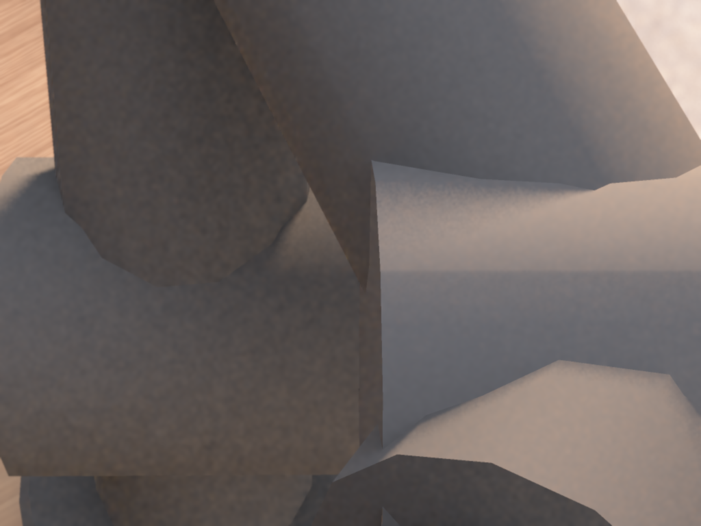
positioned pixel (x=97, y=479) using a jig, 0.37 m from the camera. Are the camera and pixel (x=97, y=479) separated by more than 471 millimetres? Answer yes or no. No
